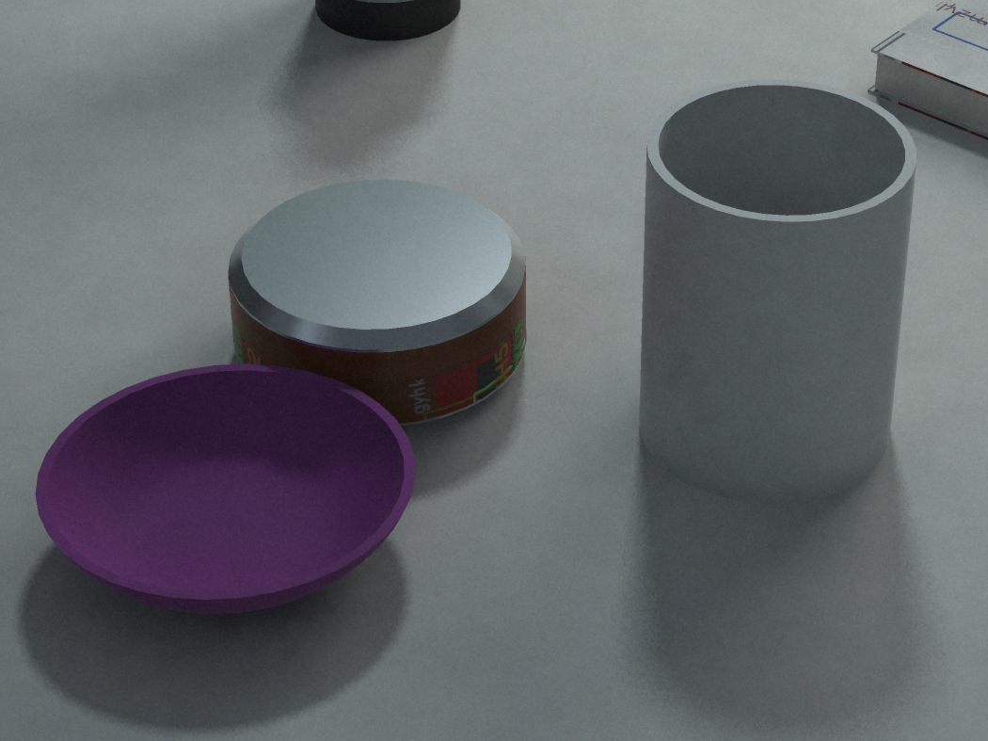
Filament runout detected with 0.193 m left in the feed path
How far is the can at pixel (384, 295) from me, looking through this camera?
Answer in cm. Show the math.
Actual size ≈ 8.3 cm
Opposite edges: (231, 304), (525, 304)
Size in pixels = 525 − 231 = 294 px
Focal length ≈ 2690 px
Depth = focal length × actual size / size in pixels = 2690 × 8.3 / 294 = 75.9 cm
